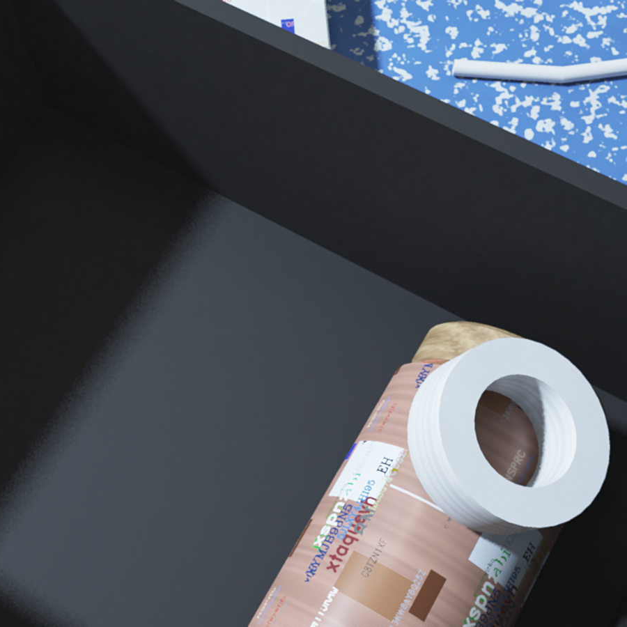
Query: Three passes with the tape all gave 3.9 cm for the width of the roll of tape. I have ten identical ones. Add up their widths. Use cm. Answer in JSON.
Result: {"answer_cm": 39}
